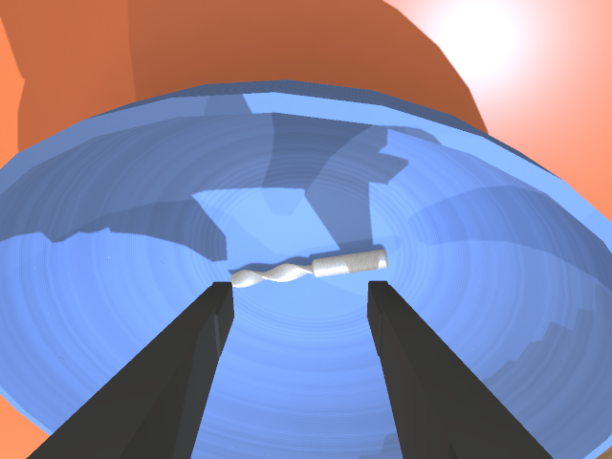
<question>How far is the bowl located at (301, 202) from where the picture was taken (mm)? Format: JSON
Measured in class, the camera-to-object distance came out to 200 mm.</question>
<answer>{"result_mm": 200}</answer>
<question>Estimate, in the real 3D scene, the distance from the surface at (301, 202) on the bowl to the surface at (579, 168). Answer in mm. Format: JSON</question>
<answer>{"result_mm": 132}</answer>
